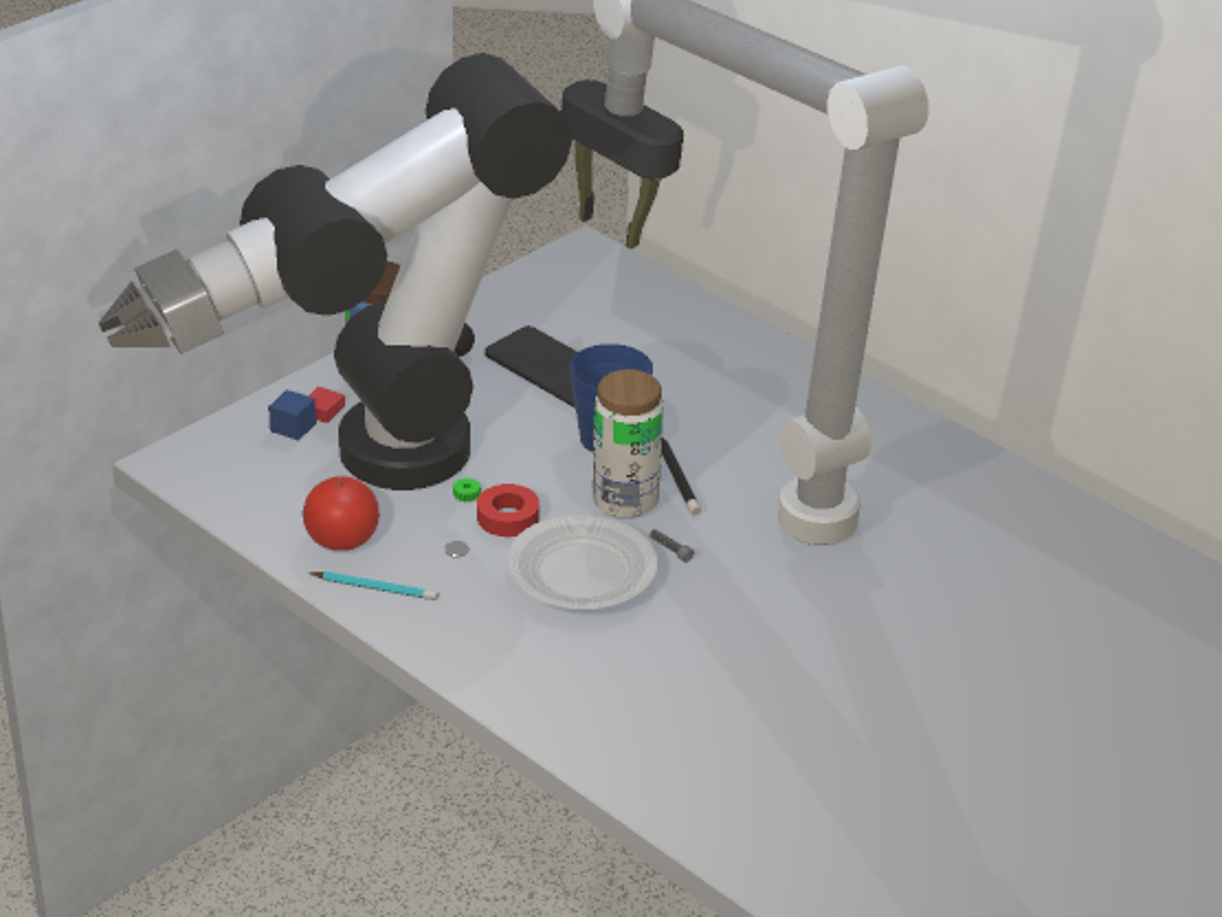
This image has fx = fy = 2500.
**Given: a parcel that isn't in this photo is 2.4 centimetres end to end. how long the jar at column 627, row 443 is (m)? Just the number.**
0.15

